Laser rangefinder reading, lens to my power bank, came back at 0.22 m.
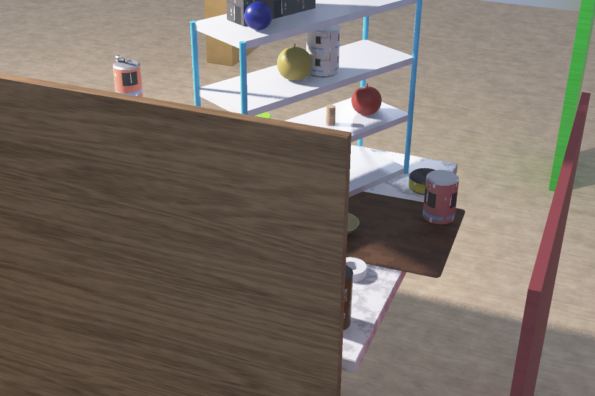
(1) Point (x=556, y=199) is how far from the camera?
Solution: 1.58 m
